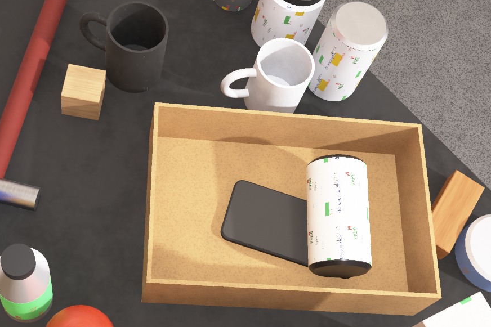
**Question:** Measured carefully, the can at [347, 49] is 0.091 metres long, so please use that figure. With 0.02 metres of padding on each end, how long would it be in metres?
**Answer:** 0.131 metres

